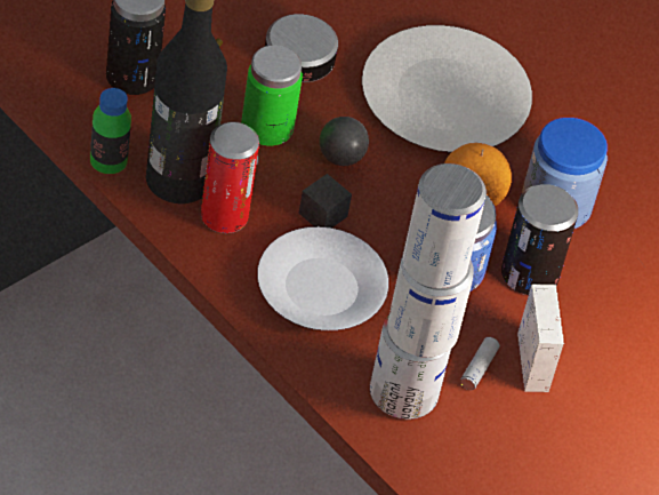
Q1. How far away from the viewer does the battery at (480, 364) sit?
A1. 2.85 metres

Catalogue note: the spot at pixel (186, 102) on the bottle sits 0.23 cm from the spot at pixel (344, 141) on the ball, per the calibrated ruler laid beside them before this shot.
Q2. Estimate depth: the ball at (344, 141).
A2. 2.98 metres

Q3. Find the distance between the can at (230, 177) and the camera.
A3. 2.87 metres

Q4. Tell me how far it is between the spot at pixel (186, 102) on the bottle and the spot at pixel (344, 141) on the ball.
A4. I think there's been a mix-up: it looks like 0.23 metres, not 0.23 cm.

